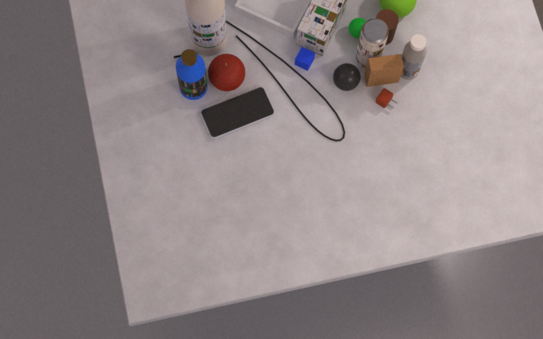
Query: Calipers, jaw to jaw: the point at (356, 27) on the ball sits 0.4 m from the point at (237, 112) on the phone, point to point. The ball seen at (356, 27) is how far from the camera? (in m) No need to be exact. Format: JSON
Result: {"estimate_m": 2.7}
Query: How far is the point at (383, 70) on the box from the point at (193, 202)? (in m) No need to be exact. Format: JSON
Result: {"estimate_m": 0.6}
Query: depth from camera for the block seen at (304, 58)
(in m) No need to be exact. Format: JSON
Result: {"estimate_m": 2.7}
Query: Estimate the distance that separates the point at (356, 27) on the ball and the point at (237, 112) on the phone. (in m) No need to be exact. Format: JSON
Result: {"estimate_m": 0.4}
